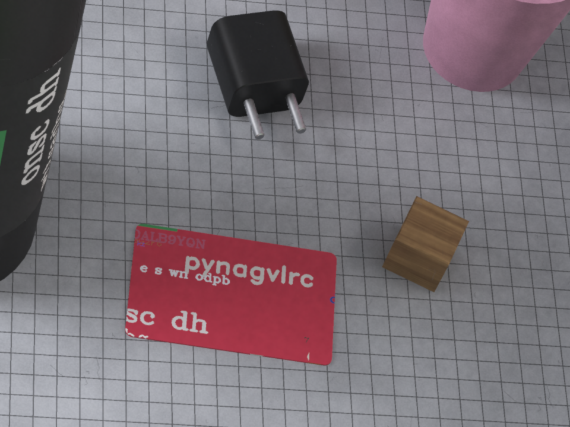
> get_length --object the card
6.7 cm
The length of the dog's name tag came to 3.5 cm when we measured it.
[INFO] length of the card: 6.7 cm.
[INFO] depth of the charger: 76.4 cm.
